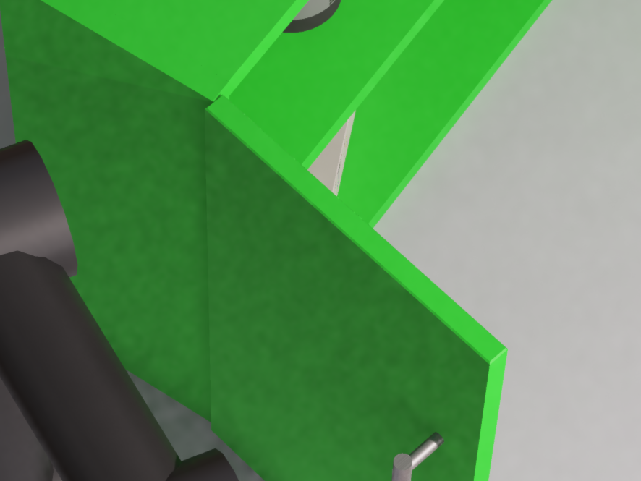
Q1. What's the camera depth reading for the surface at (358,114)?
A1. 2.27 m.

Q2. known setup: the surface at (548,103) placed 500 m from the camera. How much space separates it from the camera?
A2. Roughly 2.29 m. The 500 m figure must have the wrong number or unit.

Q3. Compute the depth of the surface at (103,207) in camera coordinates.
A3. 2 m.

